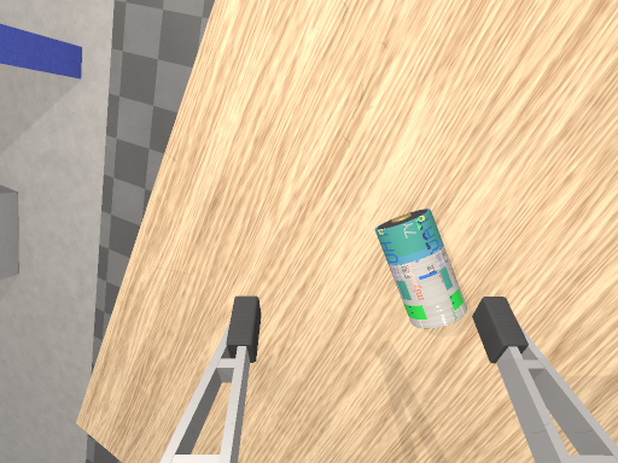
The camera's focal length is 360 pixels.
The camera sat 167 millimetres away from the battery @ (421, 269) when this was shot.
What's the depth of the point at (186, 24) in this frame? 211 millimetres
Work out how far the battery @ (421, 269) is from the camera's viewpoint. 167 millimetres
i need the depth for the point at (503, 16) 159 millimetres
